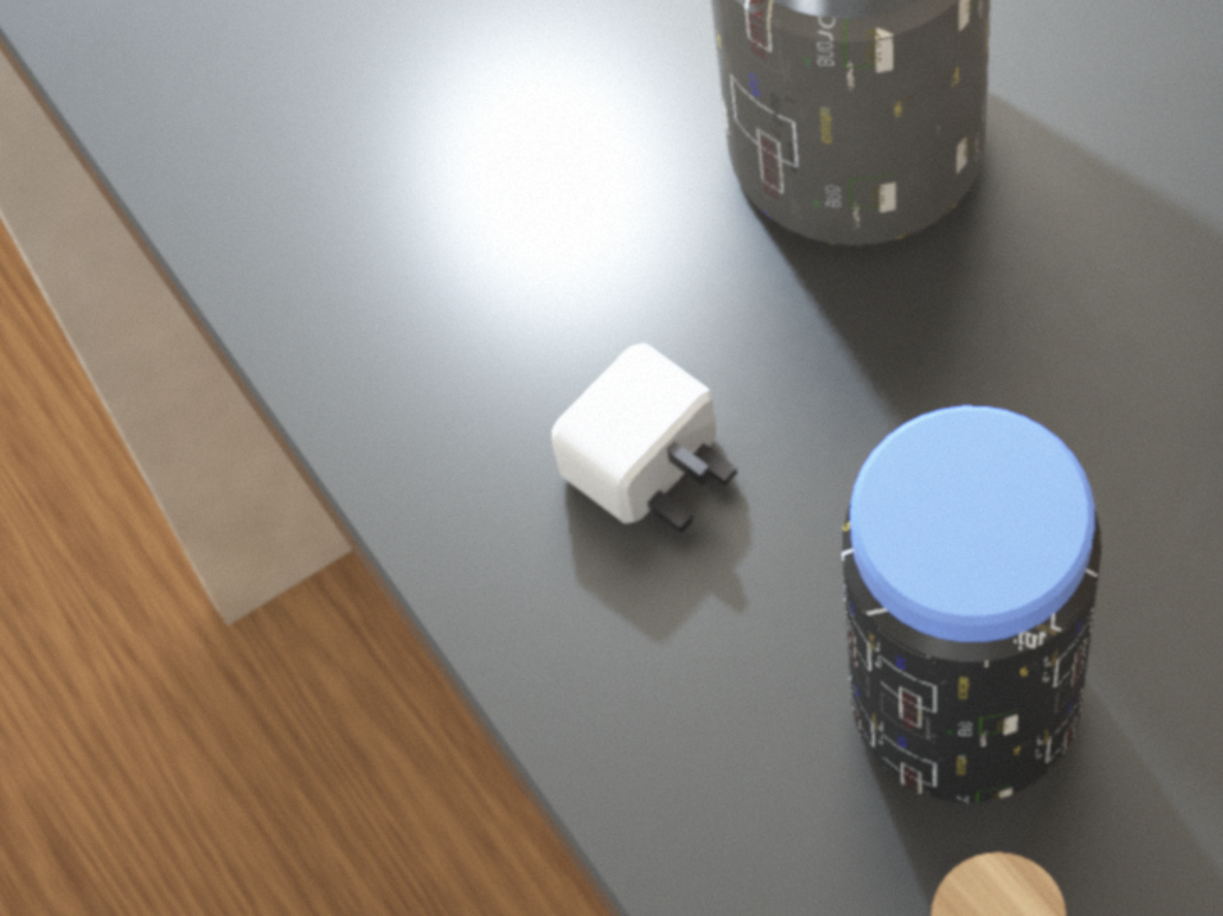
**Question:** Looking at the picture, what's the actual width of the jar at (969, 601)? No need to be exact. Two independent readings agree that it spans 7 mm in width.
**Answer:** I think there's been a mix-up: it looks like 7cm, not 7 mm.

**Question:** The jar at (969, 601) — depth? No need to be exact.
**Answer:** ~77cm

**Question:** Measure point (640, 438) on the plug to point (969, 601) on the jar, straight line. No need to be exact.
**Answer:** ~18cm

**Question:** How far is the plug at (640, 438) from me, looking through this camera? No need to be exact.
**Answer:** ~91cm

